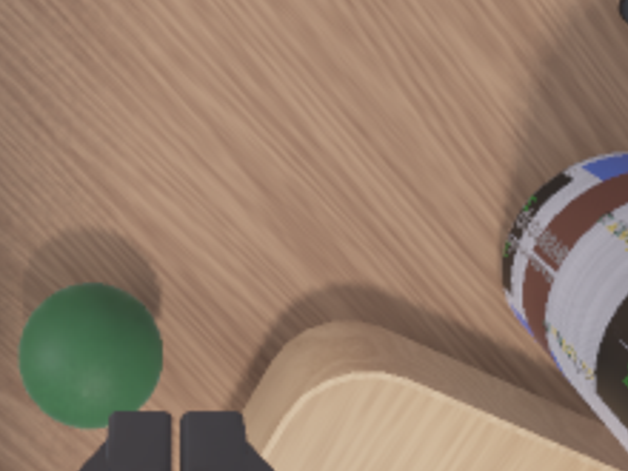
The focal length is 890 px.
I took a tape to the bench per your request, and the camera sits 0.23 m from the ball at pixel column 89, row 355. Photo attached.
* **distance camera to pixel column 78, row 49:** 0.239 m
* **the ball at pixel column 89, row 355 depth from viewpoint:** 0.23 m
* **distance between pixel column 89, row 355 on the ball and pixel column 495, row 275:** 0.127 m
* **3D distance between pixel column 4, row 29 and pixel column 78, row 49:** 0.021 m
